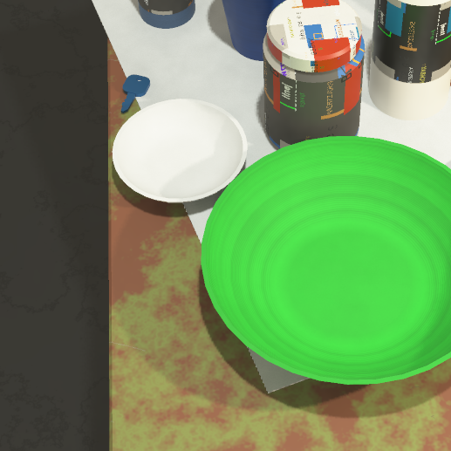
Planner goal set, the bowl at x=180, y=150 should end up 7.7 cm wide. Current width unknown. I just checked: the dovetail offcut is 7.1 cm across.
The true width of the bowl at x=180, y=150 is 9.4 cm.
